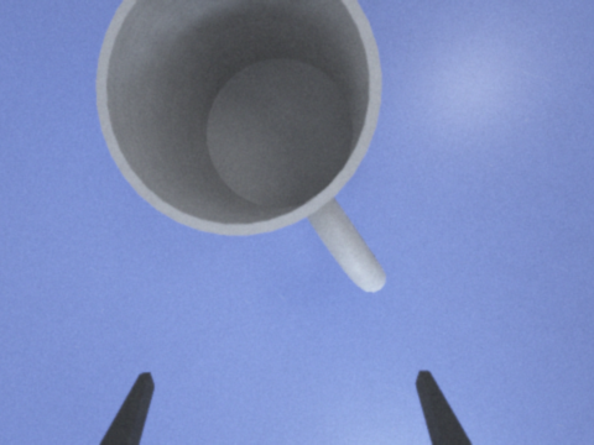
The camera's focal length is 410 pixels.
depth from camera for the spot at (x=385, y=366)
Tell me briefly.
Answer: Depth: 205 mm.
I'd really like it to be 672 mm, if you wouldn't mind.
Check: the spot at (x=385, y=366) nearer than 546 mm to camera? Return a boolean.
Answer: true
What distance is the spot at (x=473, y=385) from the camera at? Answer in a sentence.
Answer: Its depth is about 202 mm.
